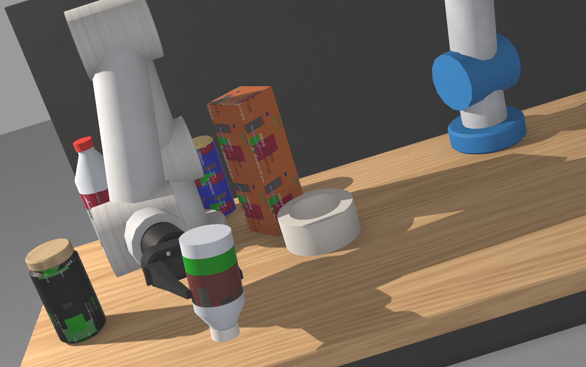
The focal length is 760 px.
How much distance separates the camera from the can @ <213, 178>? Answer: I'd say 1224 mm.
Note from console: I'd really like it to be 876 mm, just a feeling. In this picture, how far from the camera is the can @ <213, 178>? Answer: It's 1224 mm away.
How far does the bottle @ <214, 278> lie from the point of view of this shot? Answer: Close to 750 mm.
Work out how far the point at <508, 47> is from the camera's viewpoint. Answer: About 1181 mm from the camera.
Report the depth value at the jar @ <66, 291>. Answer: Around 979 mm.
